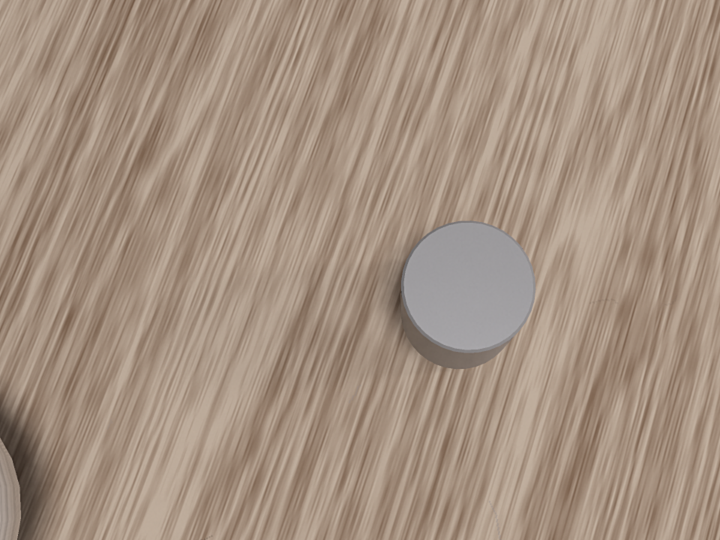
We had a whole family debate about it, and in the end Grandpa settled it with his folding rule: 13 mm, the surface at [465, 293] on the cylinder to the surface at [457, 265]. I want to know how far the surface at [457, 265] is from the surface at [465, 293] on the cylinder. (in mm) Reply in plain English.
13 mm
